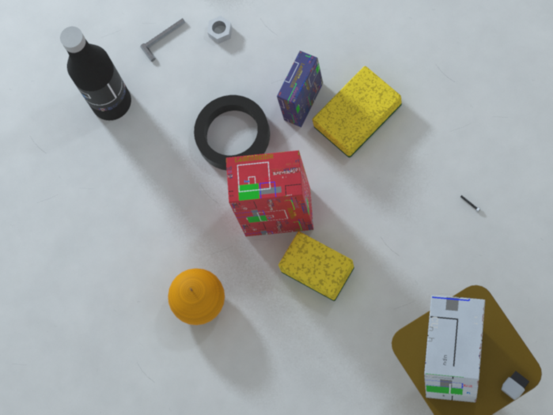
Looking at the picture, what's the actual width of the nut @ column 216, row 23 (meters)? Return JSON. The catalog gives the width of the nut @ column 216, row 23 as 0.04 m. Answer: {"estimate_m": 0.04}
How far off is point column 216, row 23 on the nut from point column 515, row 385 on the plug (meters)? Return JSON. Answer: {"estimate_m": 0.76}
